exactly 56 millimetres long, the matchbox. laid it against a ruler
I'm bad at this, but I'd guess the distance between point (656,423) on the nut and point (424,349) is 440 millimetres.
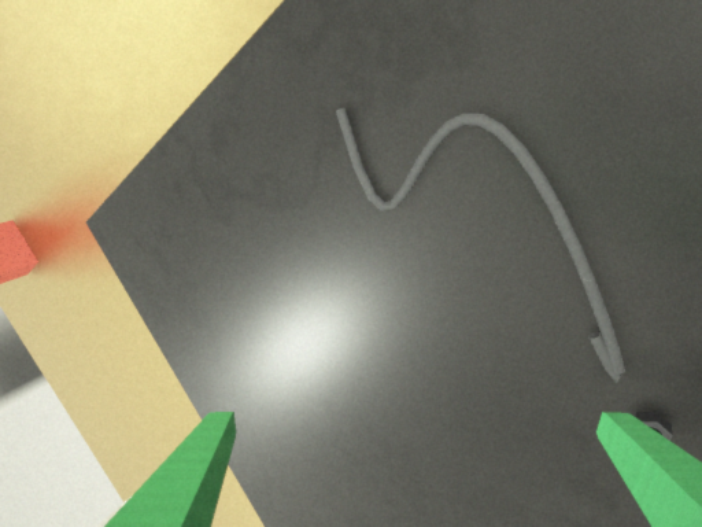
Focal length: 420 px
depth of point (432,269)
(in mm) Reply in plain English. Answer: Along the camera's viewing axis, point (432,269) is 260 millimetres out.
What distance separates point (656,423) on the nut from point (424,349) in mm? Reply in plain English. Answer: Point (656,423) on the nut and point (424,349) are 131 millimetres apart.
